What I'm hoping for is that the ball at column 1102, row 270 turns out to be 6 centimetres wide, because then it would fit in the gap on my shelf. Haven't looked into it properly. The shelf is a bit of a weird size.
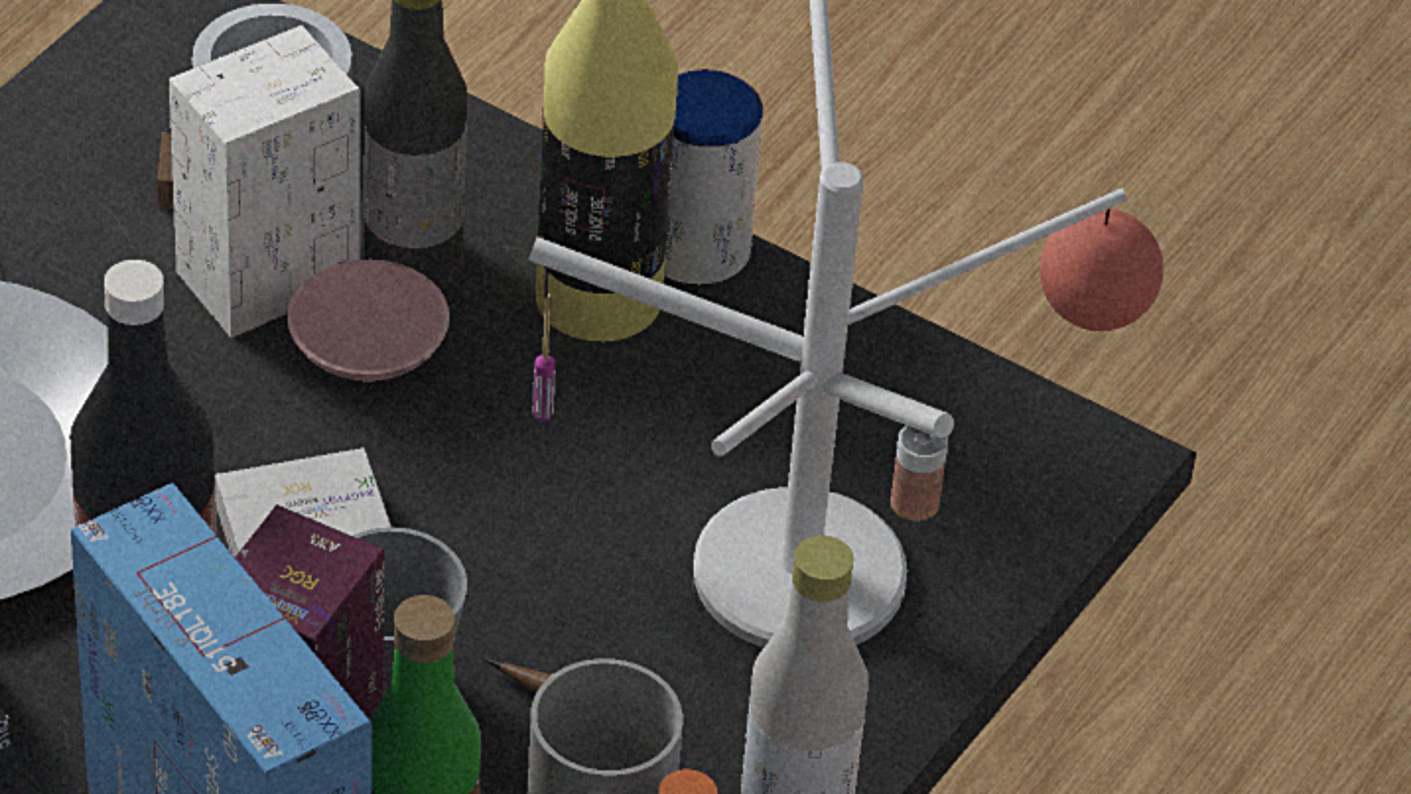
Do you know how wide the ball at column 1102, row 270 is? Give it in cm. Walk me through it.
Depth ≈ 249.0 cm
Edge pixels: (1046, 299), (1160, 248)
Size in pixels = sqrt((1160 - 1046)^2 + (299 - 248)^2) = 125 px
Focal length ≈ 4630 px
Actual size = depth * size in pixels / focal length = 249.0 * 125 / 4630 = 6.7 cm
